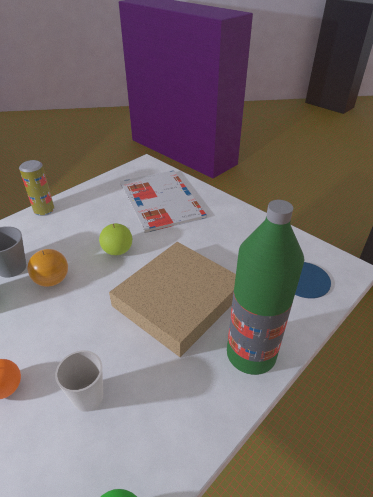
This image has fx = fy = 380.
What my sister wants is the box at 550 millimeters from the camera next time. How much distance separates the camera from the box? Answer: It's about 706 millimeters away.
